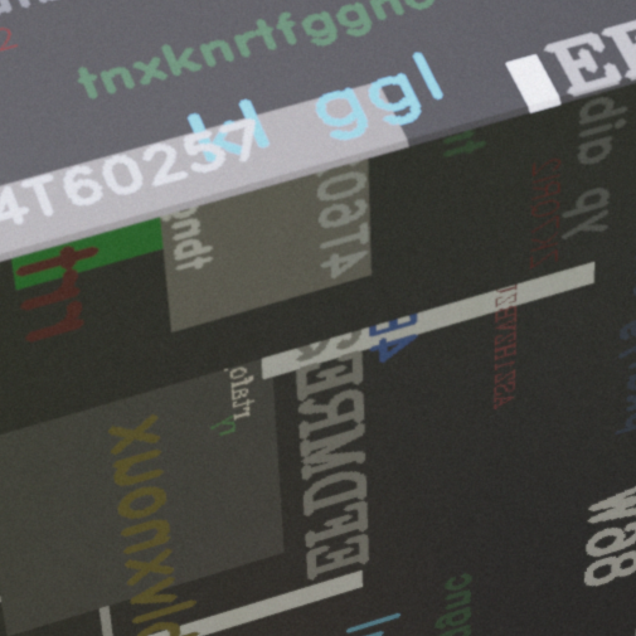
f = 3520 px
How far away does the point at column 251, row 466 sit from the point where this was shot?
About 0.613 meters from the camera.
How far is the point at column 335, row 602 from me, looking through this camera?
It's about 0.654 meters away.
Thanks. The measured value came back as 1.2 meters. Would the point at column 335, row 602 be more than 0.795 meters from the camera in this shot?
yes
